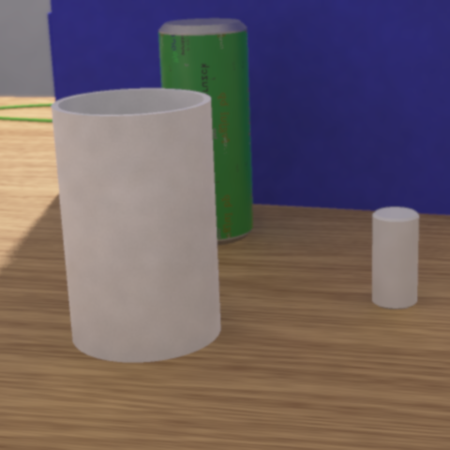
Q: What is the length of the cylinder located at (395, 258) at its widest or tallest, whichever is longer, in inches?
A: 2in.
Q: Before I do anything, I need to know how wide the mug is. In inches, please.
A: 2.7in.
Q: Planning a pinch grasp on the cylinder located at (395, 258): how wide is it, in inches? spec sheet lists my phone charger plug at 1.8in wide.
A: 0.9in.
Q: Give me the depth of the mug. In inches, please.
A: 16.6in.
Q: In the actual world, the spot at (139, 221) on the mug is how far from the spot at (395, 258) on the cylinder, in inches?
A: 5.3in.
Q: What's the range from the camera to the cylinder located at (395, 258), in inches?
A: 19in.
